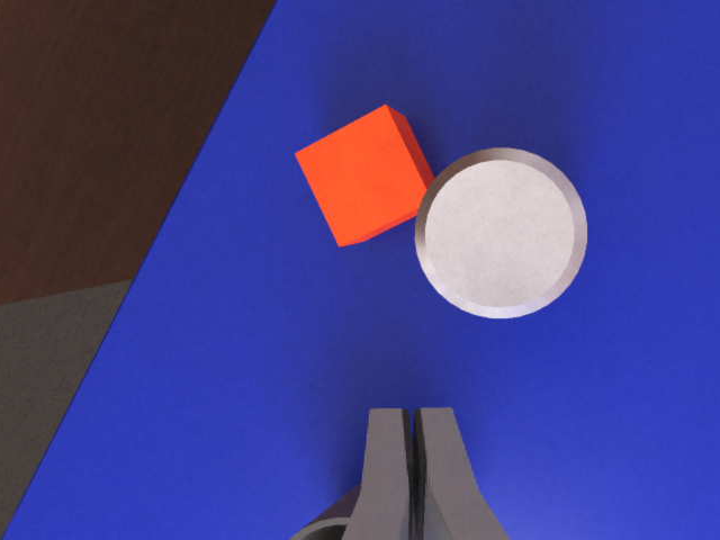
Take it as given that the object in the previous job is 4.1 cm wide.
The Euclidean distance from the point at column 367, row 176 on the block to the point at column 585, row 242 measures 12.4 cm.
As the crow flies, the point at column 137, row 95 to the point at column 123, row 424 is 64.9 cm.
